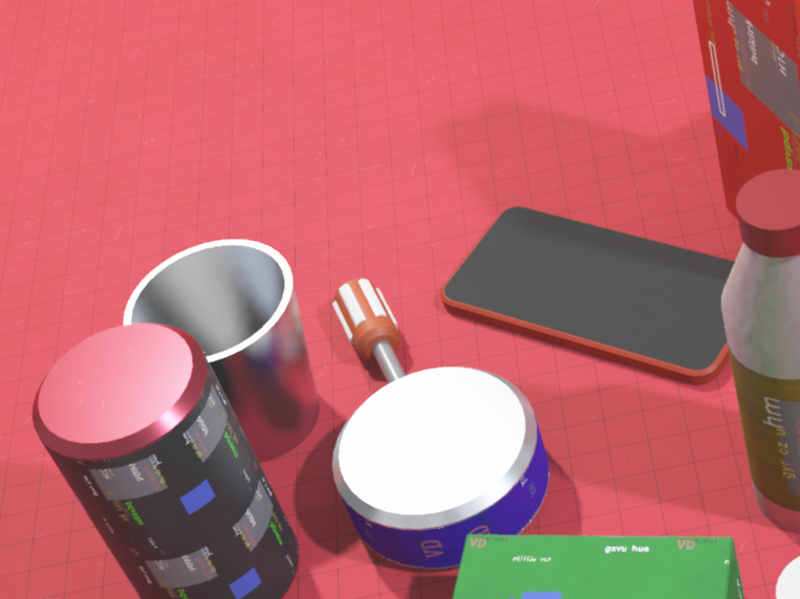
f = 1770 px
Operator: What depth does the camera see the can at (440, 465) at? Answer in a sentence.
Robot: The camera sees the can at (440, 465) at a depth of 70.4 centimeters.
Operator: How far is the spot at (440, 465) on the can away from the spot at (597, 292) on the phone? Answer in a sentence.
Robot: The direct distance between the spot at (440, 465) on the can and the spot at (597, 292) on the phone works out to 13 centimeters.
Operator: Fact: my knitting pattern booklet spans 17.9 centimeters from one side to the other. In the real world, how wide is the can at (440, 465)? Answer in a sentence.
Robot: The physical width of the can at (440, 465) comes out to 8.2 centimeters.
